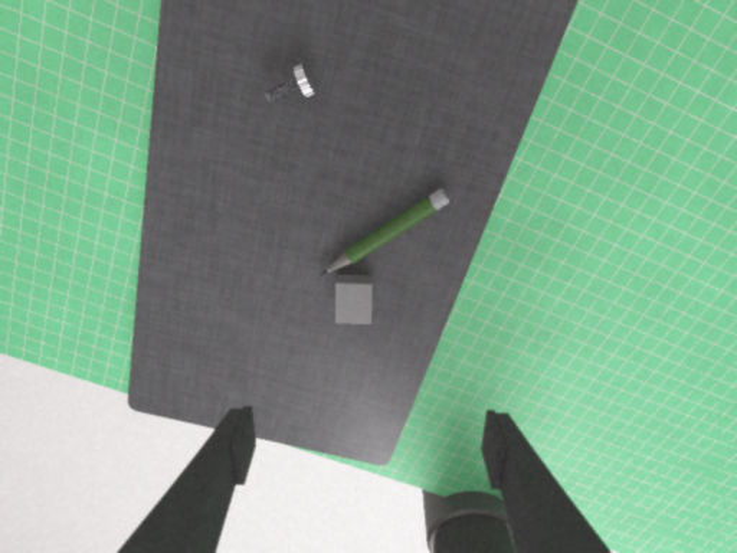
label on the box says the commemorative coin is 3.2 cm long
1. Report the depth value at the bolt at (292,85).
31.2 cm
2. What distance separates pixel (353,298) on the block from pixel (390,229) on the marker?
6.1 cm
